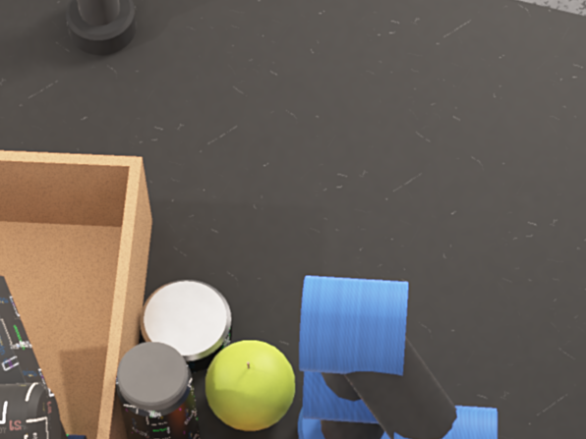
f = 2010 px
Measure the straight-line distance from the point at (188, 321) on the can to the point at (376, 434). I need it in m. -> 0.21
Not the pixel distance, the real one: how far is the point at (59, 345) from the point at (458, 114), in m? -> 0.46
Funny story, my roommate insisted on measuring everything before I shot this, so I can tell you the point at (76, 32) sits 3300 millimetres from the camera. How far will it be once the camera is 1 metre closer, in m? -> 2.3
